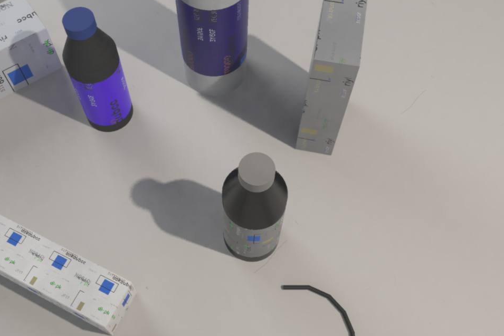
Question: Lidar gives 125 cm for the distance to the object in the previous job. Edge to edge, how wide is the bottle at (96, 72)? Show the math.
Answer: Distance ≈ 57.7 cm
Endpoints: (71, 79), (119, 59)
Size in pixels = √((119 - 71)² + (79 - 59)²) = 52 px
Focal length ≈ 570 px
Physical size = distance × size in pixels / focal length = 57.7 × 52 / 570 = 5.3 cm
